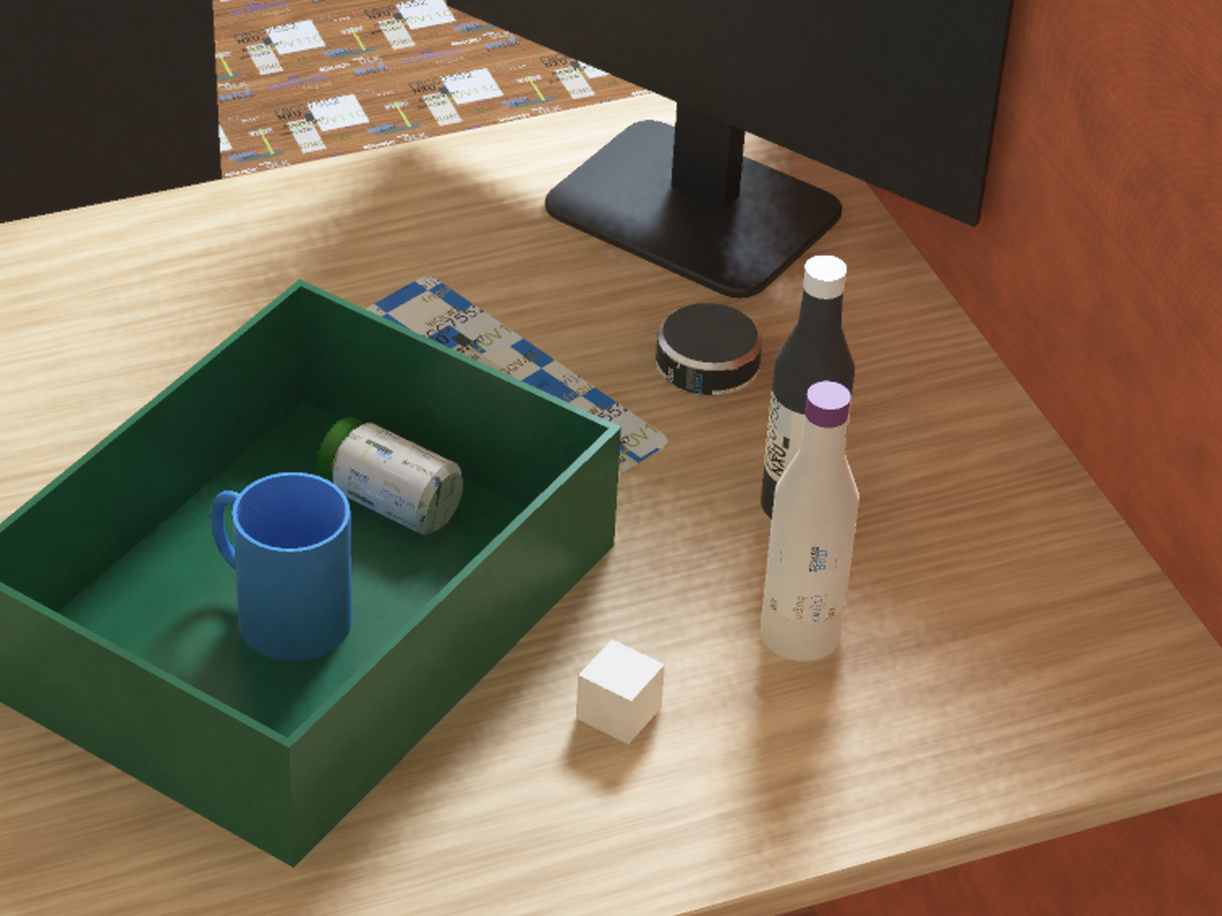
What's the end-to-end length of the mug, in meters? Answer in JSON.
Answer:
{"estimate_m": 0.14}
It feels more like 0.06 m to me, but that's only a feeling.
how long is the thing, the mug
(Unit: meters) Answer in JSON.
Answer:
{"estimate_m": 0.14}
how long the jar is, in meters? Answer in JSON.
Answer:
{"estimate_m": 0.11}
